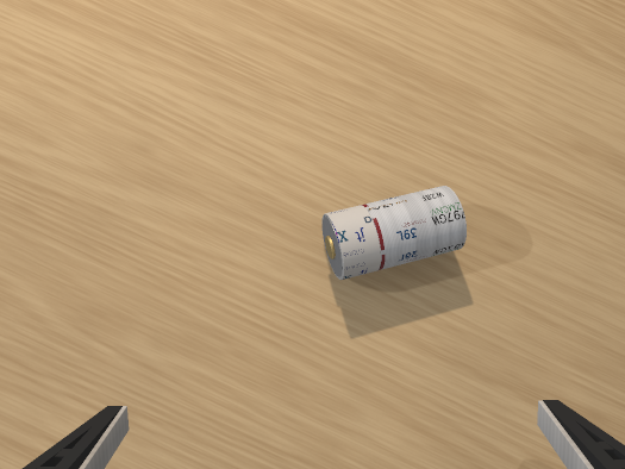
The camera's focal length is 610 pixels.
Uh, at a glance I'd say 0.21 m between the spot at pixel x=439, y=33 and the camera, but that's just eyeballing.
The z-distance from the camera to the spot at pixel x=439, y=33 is 0.28 m.
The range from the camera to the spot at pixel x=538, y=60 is 0.29 m.
